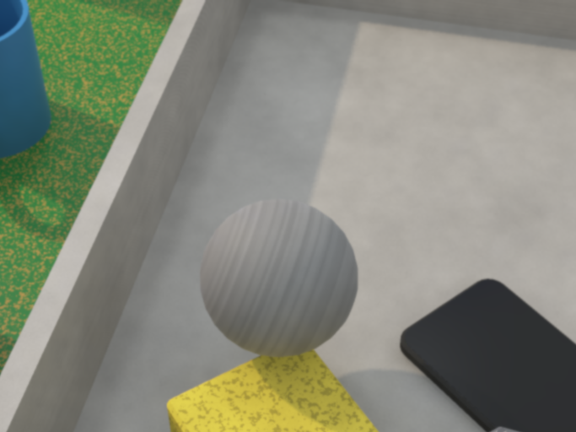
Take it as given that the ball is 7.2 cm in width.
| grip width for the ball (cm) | 7.2 |
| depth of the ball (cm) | 46.5 |
